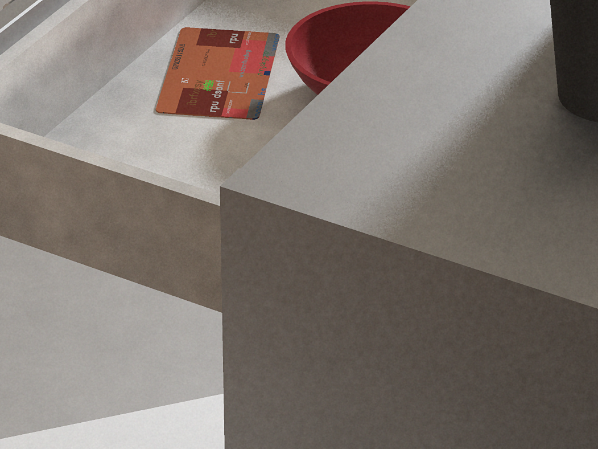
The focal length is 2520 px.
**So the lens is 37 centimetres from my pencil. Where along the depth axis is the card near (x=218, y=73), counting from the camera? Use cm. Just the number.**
132.8

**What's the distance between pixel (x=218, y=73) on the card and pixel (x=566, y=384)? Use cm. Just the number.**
35.4

